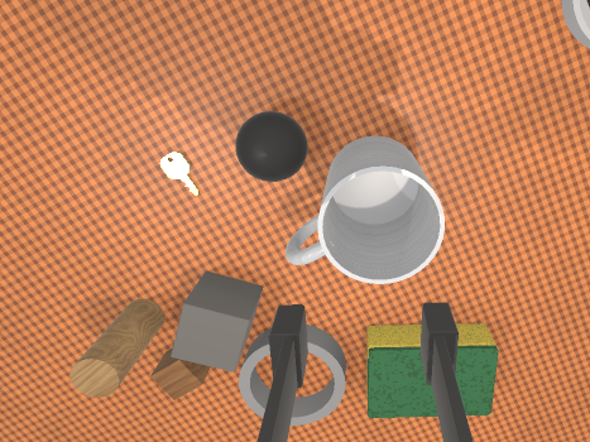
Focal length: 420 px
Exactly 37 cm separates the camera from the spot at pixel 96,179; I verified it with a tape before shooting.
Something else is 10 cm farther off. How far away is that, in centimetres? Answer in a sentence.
That comes to 47 cm.
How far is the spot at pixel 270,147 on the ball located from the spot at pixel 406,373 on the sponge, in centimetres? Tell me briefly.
Straight line: 22.6 cm.
